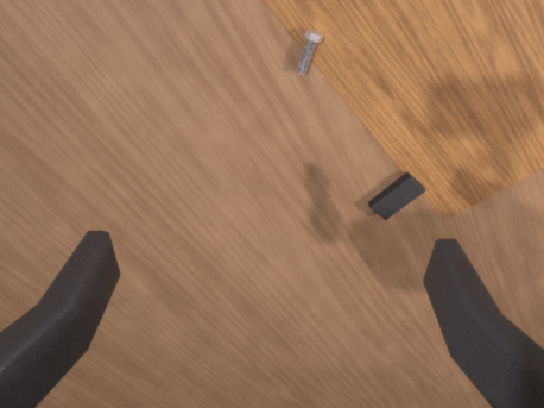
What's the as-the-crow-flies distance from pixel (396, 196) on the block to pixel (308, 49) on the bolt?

I'd say 5.3 inches.

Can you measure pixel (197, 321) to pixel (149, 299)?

That's roughly 2.2 inches.

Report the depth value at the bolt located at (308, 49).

Somewhere near 9.5 inches.

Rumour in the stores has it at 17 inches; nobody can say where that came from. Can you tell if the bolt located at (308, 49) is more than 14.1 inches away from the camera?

Nope

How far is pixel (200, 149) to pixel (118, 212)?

The distance is about 3.7 inches.

